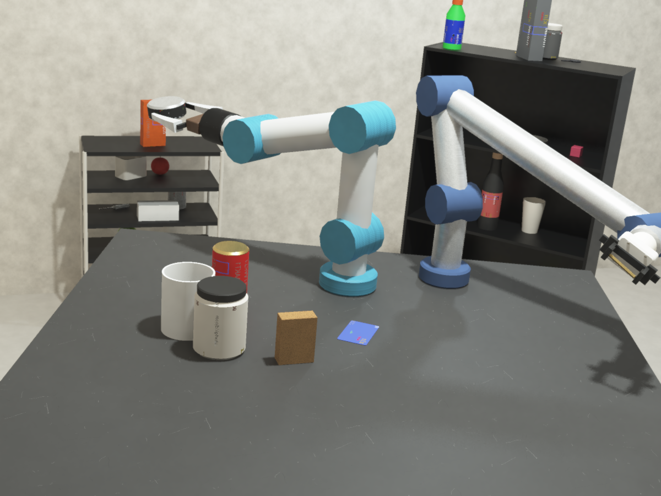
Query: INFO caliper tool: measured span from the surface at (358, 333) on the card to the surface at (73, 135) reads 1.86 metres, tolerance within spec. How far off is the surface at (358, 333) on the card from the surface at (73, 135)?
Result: 1.86 metres
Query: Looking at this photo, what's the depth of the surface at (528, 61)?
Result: 1.93 metres
